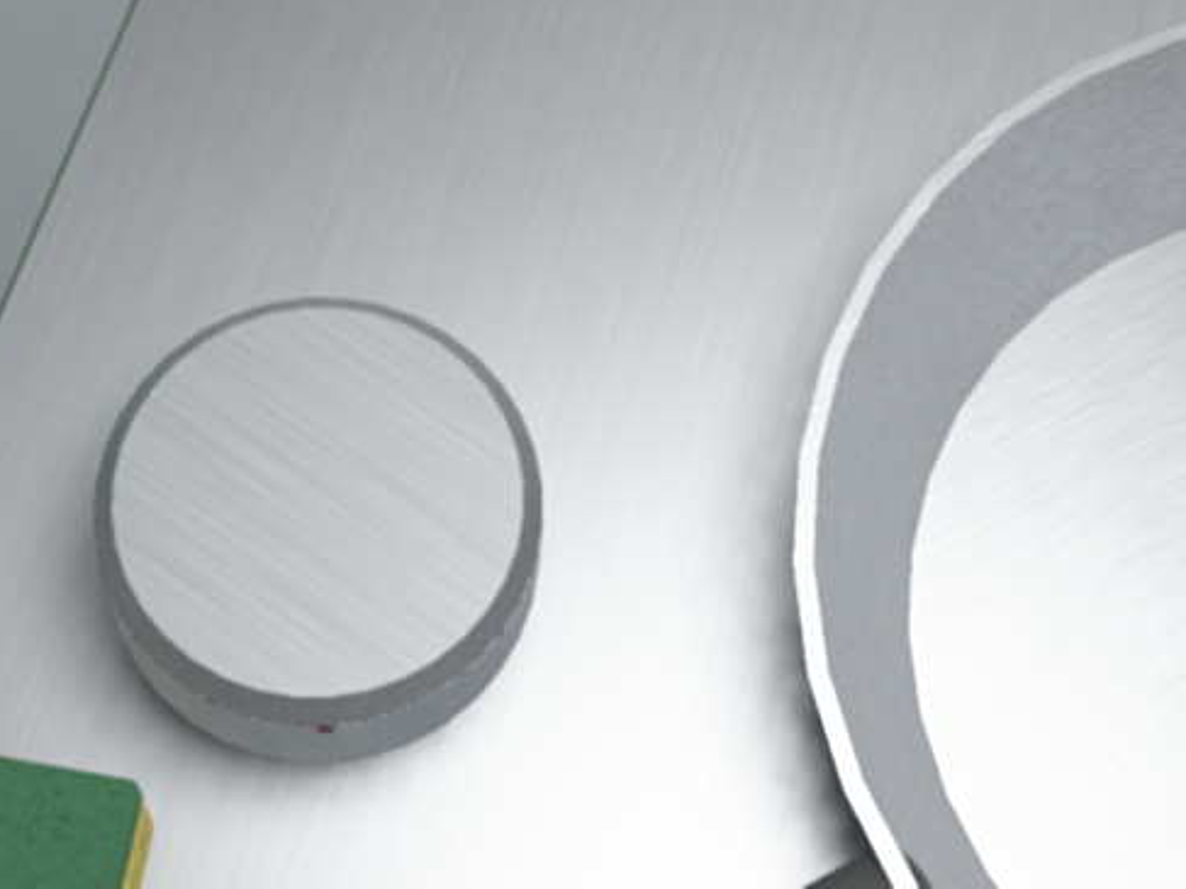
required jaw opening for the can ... 3.3 inches
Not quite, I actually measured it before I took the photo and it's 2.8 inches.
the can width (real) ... 2.8 inches
